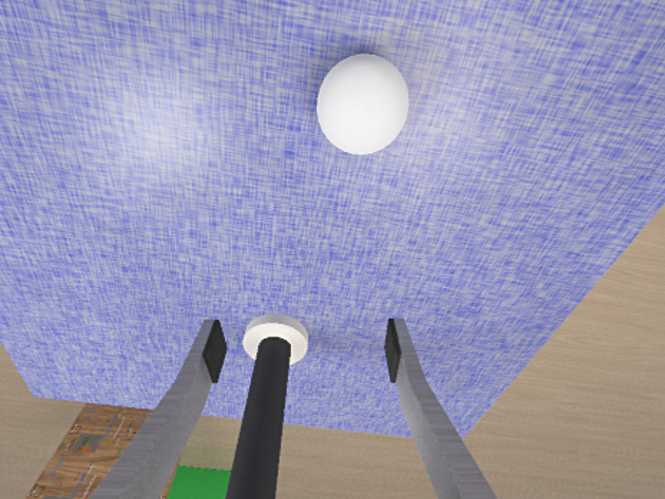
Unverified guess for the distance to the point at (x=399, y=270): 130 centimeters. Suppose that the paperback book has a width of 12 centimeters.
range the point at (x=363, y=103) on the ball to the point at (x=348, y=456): 254.4 centimeters
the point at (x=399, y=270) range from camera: 40.3 centimeters
